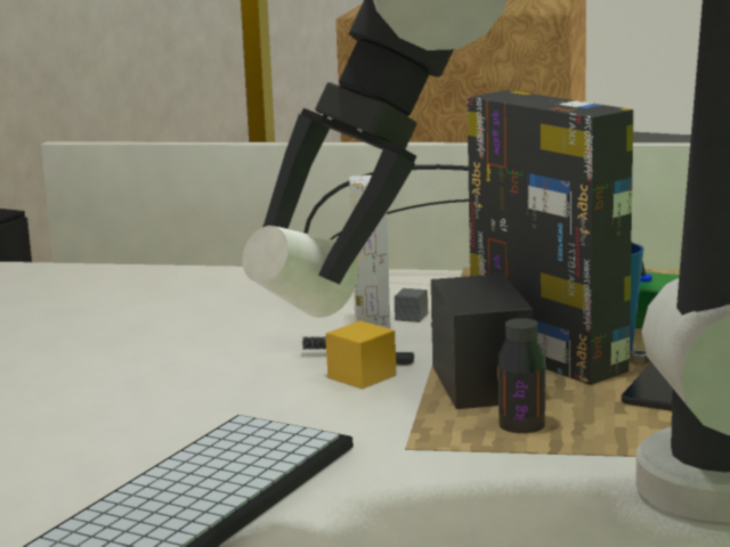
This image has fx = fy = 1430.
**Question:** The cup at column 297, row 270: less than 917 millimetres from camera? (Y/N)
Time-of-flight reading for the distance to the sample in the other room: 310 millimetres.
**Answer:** N.

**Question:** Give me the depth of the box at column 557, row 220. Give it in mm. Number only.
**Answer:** 1462

